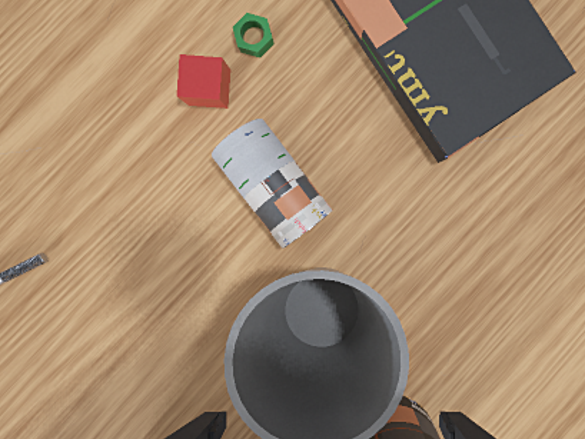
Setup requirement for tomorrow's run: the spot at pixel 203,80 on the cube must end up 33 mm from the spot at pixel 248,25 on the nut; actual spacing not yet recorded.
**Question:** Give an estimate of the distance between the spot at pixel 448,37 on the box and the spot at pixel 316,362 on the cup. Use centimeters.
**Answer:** about 18.1 cm

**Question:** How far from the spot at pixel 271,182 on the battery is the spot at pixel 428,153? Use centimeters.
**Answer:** about 9.3 cm

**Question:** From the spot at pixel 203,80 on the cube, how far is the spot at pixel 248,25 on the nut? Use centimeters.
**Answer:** about 4.3 cm

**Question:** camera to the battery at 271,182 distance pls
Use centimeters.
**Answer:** about 24.6 cm

